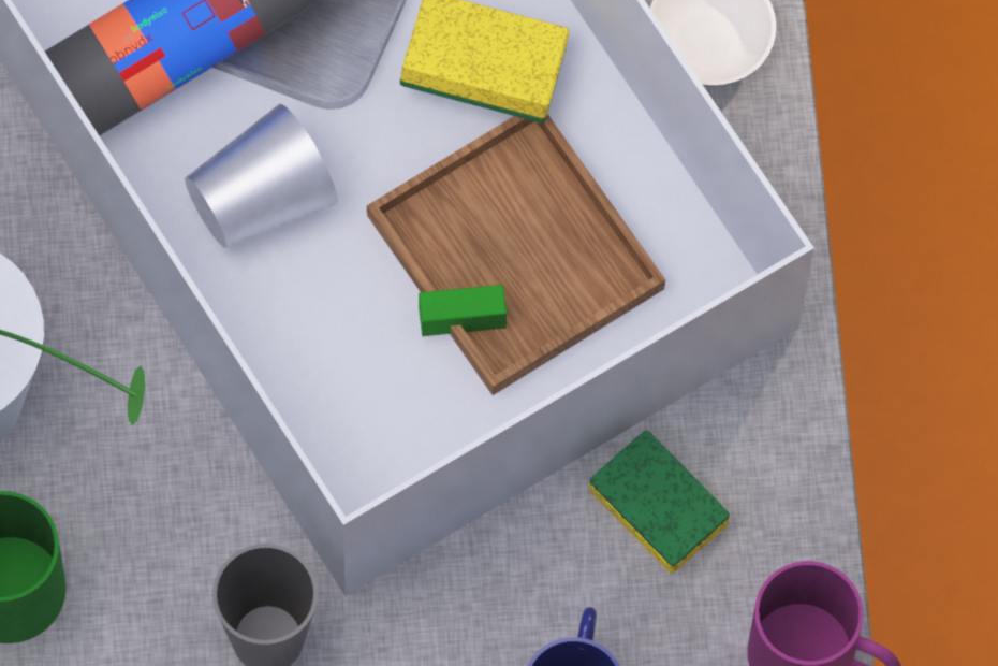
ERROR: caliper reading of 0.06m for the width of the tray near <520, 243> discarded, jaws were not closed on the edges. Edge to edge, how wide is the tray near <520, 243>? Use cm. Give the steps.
Distance from the camera ≈ 453.8 cm
Edges: (456, 288), (600, 188)
Apparent size = √((600 - 456)² + (288 - 188)²) = 175 px
Focal length ≈ 6030 px
Actual size = distance from the camera · apparent size / focal length = 453.8 · 175 / 6030 = 13.2 cm
